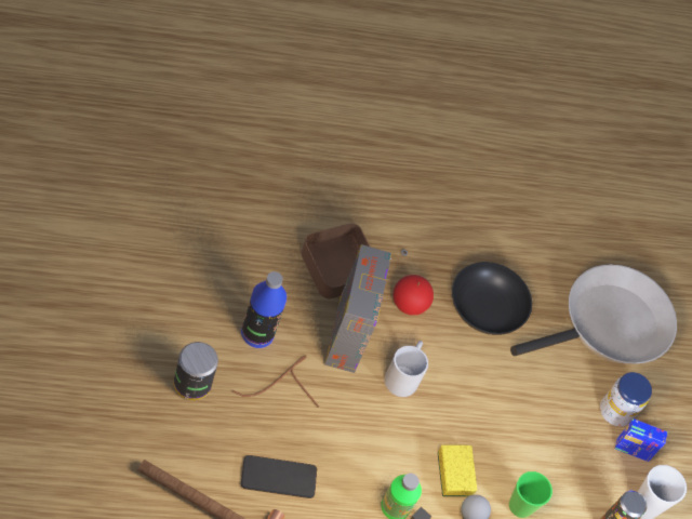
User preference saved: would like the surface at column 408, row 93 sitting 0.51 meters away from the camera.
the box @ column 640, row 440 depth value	2.89 meters
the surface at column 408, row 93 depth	3.33 meters
